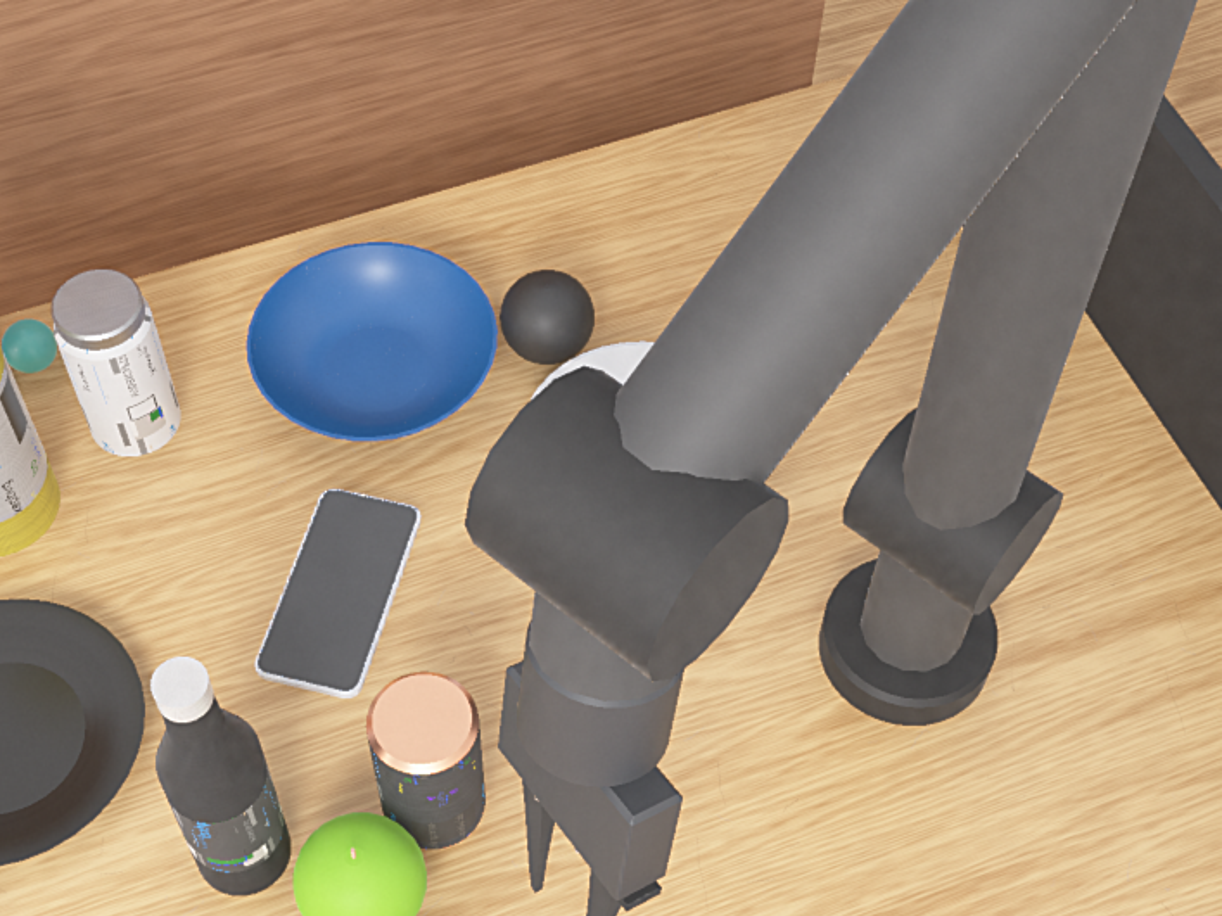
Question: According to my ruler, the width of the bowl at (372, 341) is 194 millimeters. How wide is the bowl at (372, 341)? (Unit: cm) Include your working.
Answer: Actual size: about 19.4 cm (your figure)
So the width is 19.4 cm.
